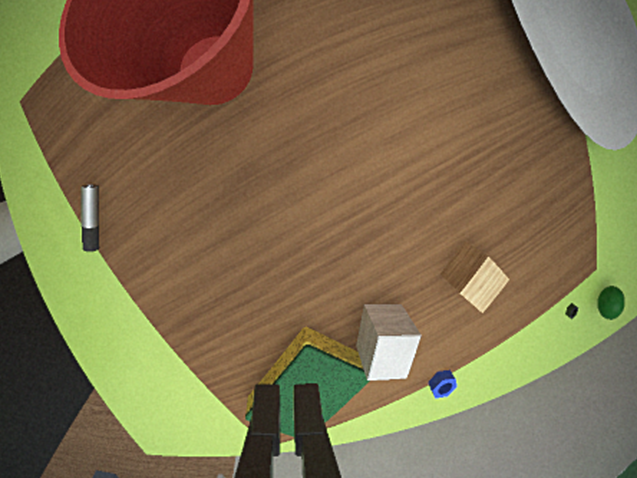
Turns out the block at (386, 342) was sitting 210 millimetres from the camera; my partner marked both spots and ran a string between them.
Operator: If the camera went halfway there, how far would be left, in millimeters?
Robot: It works out to 105 millimetres.
